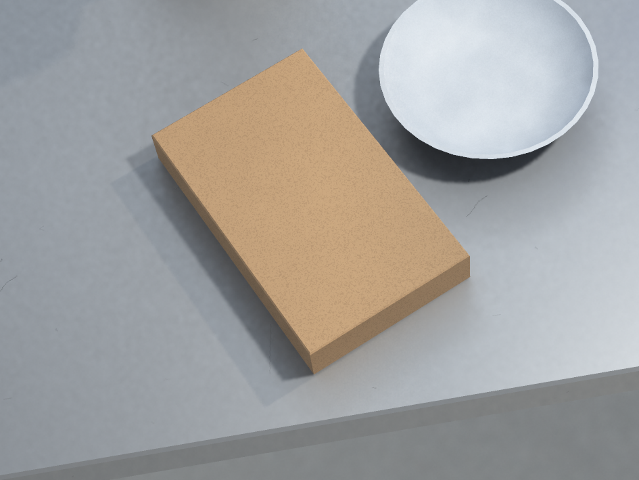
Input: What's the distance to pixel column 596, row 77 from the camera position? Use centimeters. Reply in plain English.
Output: Around 100.6 centimetres.
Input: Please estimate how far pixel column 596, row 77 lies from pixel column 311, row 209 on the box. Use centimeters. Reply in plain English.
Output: The distance is about 18.8 centimetres.
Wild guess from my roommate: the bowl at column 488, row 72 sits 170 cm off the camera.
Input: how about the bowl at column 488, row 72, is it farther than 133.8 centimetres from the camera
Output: No.
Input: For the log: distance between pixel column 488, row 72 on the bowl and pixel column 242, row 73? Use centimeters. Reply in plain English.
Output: Looks like 15.3 centimetres.
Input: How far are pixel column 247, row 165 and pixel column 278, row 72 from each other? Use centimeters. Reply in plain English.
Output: About 6.8 centimetres, straight-line.
